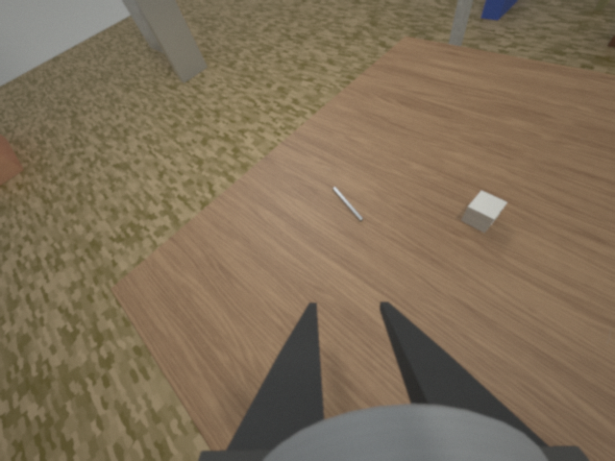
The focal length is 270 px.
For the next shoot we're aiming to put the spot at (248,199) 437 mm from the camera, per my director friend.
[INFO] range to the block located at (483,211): 300 mm
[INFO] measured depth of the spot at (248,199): 413 mm
